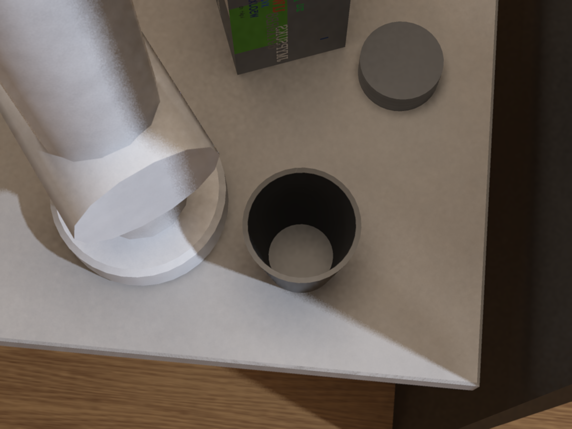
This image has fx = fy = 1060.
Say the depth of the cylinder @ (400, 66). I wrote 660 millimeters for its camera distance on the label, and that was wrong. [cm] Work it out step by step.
Real size ≈ 5.4 cm
Edges: (359, 58), (441, 74)
Size in pixels = √((441 - 359)² + (74 - 58)²) = 84 px
Depth = focal length · real size / size in pixels = 1060 · 5.4 / 84 = 68.1 cm
